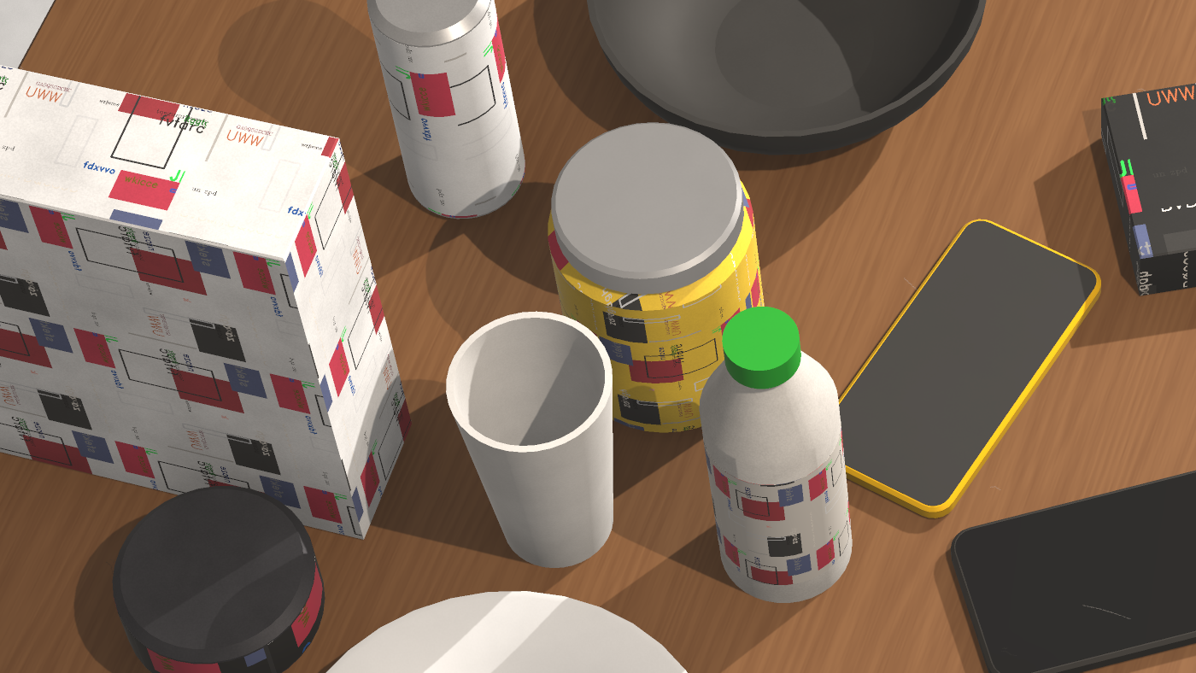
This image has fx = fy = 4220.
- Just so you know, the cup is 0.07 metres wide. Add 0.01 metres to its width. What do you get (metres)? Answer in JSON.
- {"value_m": 0.08}
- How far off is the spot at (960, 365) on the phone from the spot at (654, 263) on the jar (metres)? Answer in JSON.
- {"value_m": 0.19}
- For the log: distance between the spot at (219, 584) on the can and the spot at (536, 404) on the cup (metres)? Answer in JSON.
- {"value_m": 0.17}
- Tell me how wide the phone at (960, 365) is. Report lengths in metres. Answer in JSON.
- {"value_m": 0.08}
